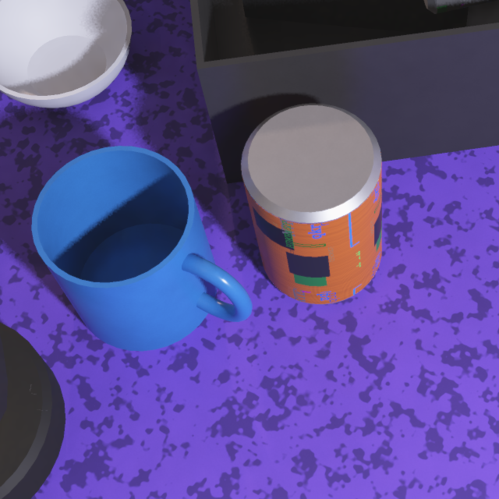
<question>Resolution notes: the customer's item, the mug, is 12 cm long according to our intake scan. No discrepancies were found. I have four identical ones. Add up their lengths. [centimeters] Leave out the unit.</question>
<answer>48</answer>
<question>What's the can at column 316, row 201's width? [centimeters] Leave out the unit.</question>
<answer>7.1</answer>
